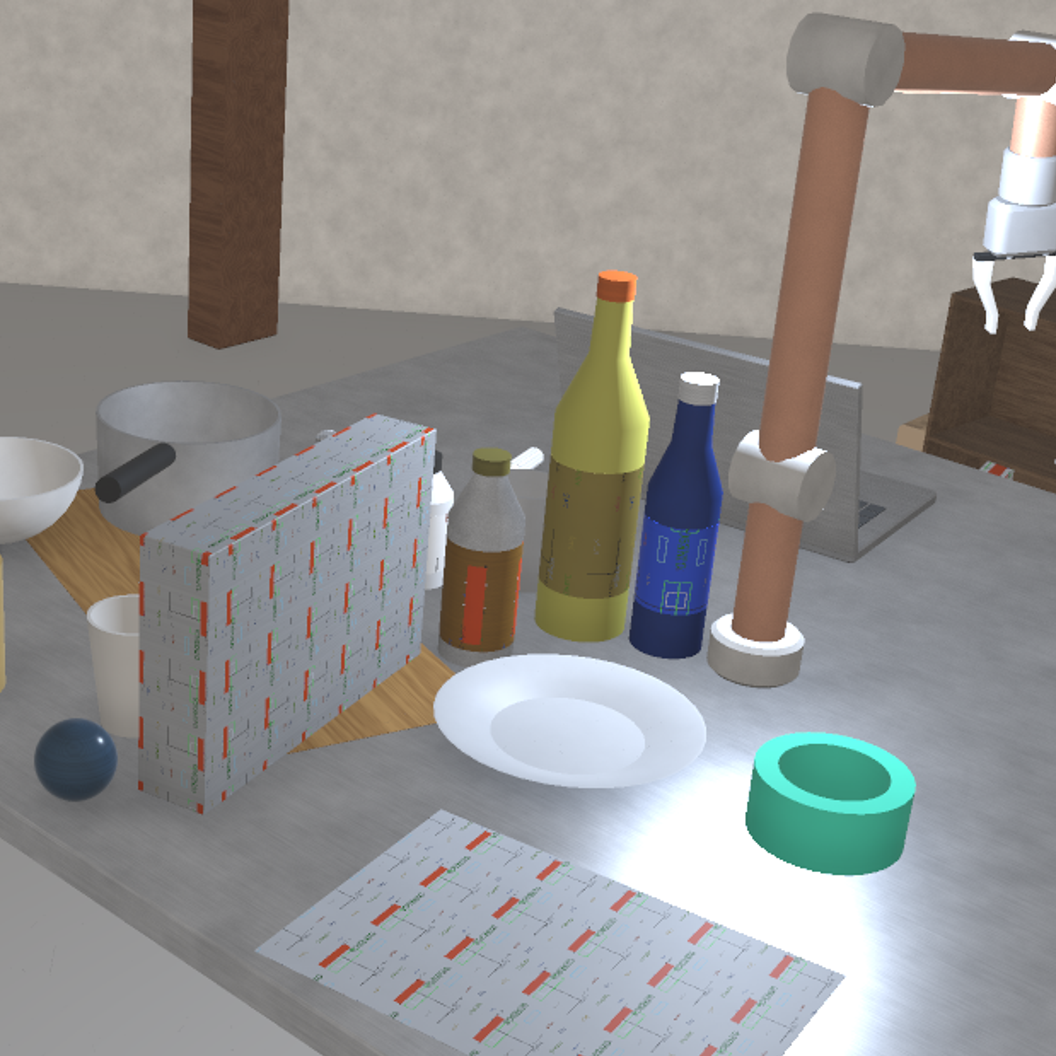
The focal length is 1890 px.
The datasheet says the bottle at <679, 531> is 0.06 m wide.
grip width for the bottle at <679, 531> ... 0.06 m
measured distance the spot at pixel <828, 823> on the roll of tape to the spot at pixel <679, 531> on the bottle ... 0.33 m
